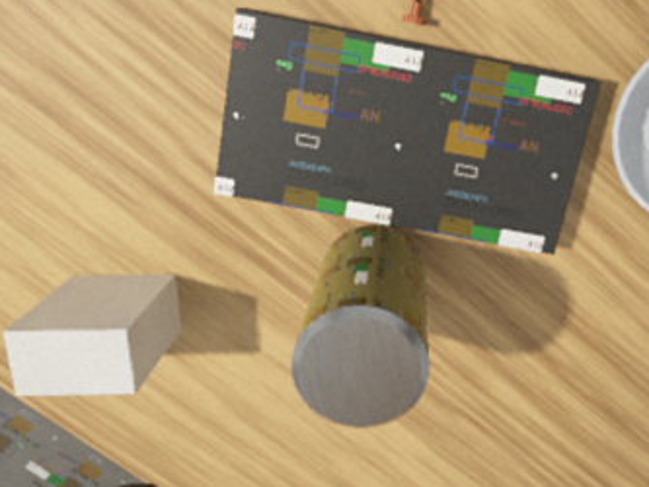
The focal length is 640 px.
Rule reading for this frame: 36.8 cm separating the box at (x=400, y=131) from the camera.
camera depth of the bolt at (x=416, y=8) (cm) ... 35.2
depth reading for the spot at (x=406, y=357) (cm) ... 30.5
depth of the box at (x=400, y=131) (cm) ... 36.8
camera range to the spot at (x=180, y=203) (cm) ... 42.3
